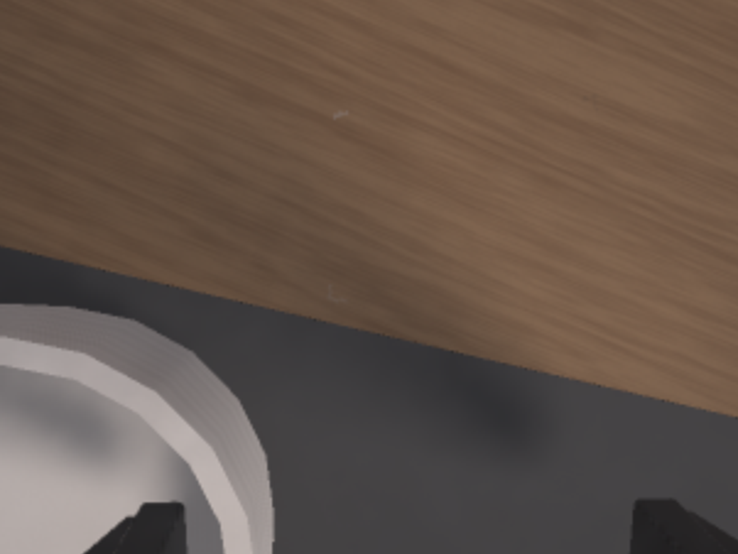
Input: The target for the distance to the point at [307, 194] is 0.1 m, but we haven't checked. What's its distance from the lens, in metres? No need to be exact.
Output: About 0.12 m.
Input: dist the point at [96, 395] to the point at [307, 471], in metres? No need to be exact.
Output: About 0.04 m.
